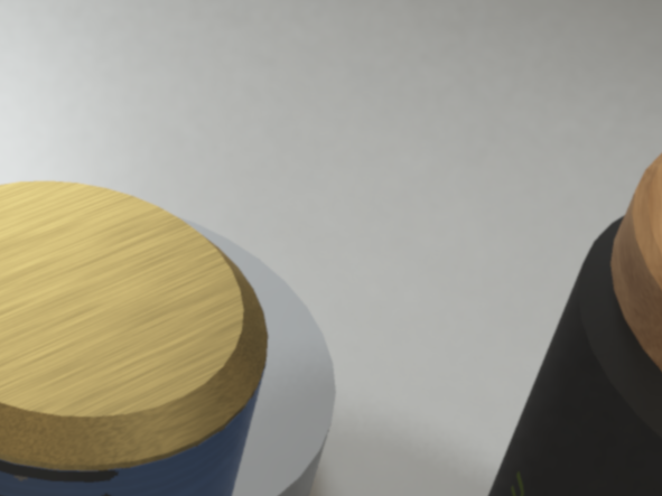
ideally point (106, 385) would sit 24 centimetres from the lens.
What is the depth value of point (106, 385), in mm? ~199 mm
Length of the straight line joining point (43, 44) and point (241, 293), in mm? ~294 mm
